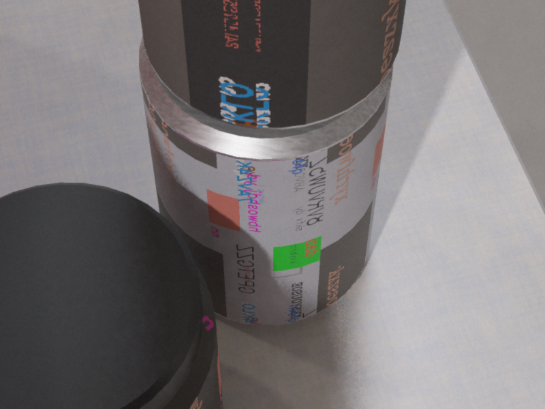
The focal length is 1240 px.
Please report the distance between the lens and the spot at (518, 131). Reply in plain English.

Maybe 155.2 centimeters.

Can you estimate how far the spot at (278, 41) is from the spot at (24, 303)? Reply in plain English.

They're about 9.7 centimeters apart.

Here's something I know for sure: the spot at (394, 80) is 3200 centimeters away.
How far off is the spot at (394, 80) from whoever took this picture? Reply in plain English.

About 48.9 centimeters, going by the photo. Is 3200 centimeters a typo?

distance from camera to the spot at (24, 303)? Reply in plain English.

The depth is 32.8 centimeters.

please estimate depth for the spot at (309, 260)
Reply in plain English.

The camera is 39.4 centimeters from the spot at (309, 260).

